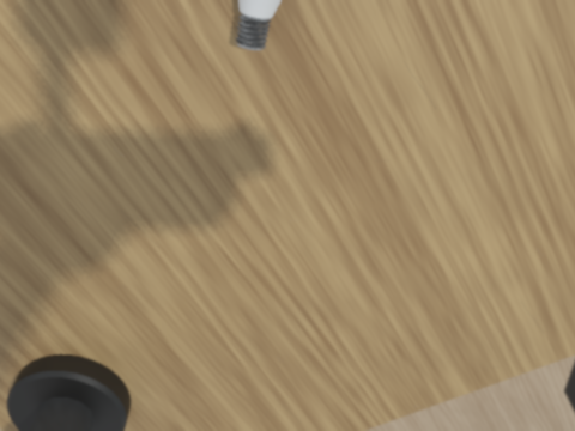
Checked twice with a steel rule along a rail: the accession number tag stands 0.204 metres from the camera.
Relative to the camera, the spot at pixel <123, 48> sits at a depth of 0.35 metres.
